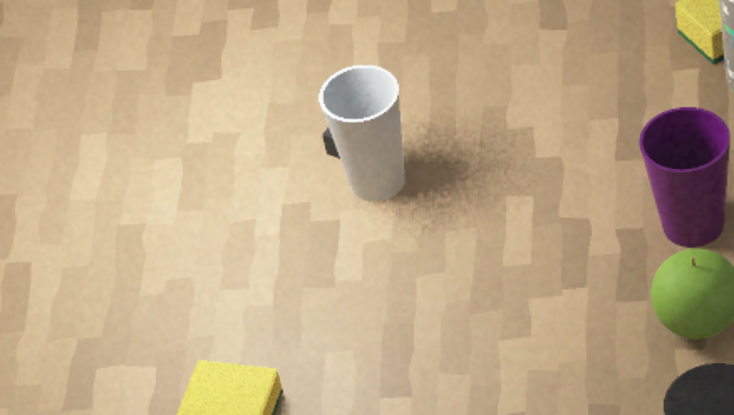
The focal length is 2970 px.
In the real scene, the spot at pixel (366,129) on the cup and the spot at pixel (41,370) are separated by 35 cm, point to point.
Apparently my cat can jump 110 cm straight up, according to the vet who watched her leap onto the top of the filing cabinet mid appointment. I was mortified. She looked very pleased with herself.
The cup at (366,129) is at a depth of 259 cm.
